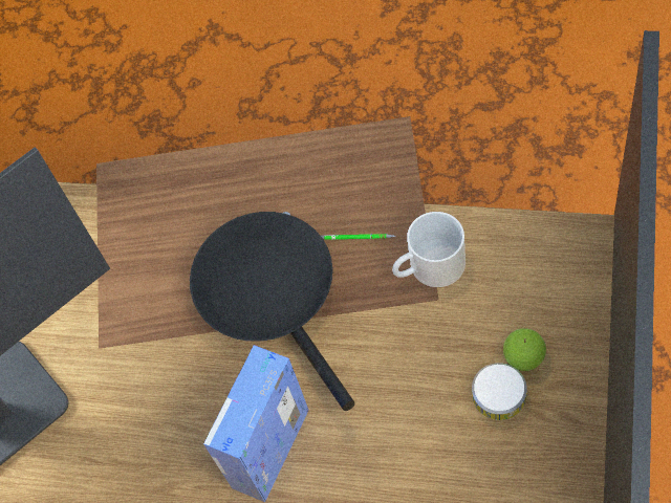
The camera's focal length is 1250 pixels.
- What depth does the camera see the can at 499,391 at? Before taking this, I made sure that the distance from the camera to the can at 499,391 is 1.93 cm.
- I think there's been a mix-up: it looks like 1.93 metres, not 1.93 cm.
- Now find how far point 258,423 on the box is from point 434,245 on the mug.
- Roughly 0.5 metres.
